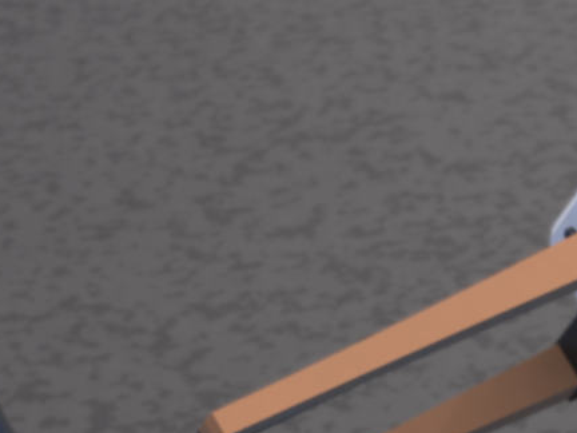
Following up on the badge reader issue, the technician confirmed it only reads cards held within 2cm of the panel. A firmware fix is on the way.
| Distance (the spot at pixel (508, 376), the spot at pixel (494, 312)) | 10cm |
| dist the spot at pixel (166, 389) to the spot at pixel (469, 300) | 52cm |
